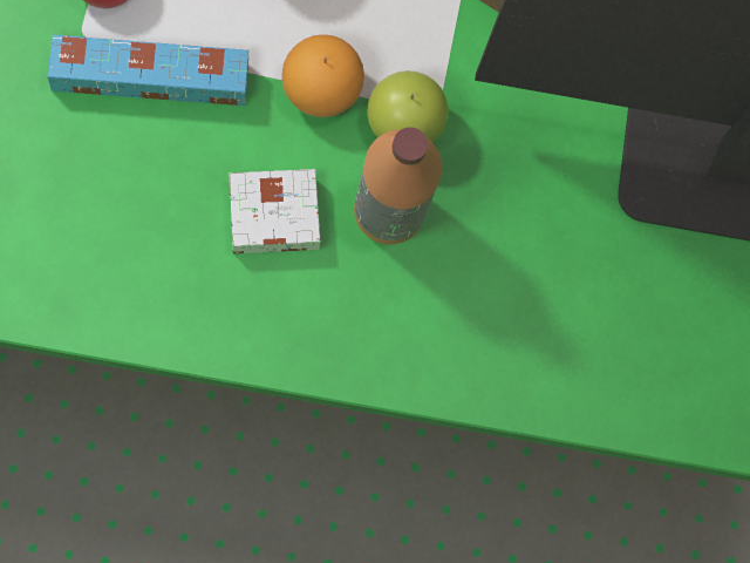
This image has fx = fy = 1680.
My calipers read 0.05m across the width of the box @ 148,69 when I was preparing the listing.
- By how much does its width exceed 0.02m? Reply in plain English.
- Going by the figure you gave, it's 0.03m.
